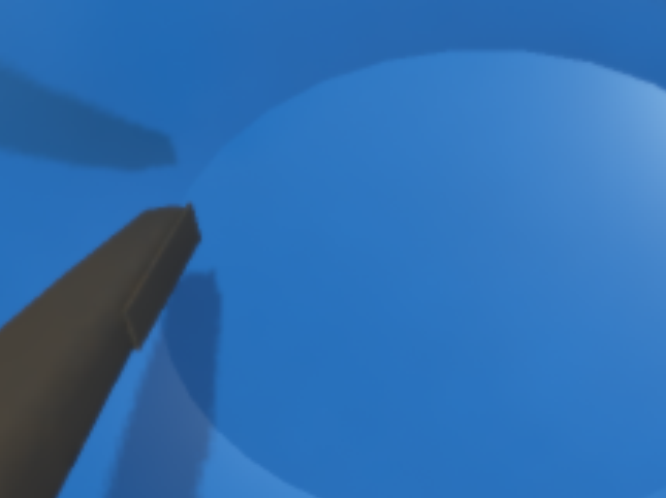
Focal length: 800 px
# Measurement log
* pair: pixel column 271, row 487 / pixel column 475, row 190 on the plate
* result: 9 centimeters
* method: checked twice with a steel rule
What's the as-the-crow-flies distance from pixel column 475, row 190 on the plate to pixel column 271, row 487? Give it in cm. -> 9 cm.
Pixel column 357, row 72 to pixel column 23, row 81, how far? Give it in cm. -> 4.7 cm.
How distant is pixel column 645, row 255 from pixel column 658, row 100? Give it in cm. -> 3.2 cm.
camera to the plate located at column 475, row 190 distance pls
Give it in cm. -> 13.4 cm.
